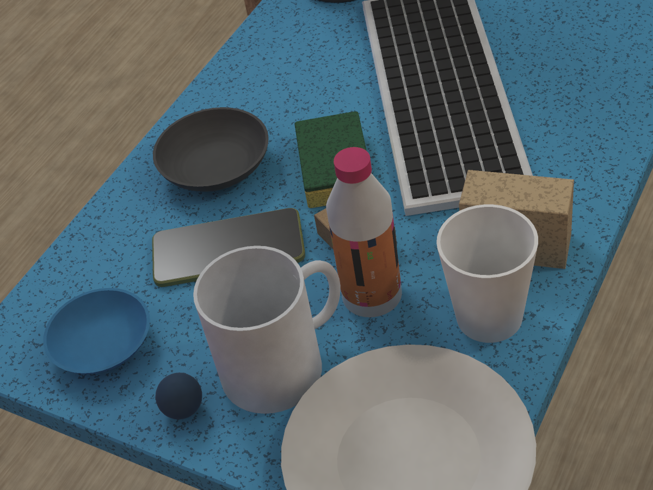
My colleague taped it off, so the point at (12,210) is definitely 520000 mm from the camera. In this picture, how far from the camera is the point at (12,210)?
It looks closer to 2369 mm, so I'd double-check that 520000 mm.
